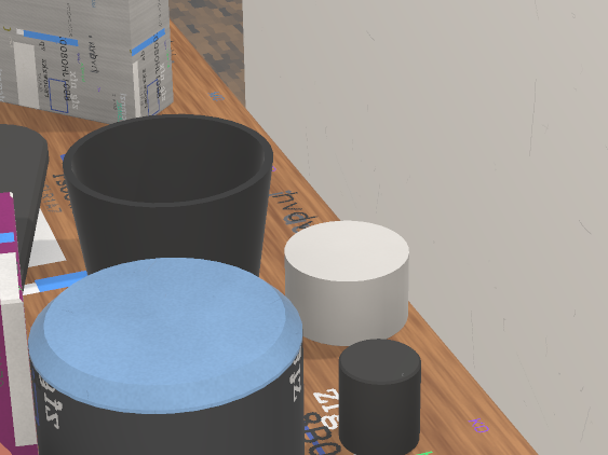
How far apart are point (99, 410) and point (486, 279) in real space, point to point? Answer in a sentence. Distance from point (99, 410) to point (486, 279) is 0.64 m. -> No need to estimate: it's 0.64 m.
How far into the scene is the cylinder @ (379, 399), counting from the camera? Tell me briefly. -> 0.505 m.
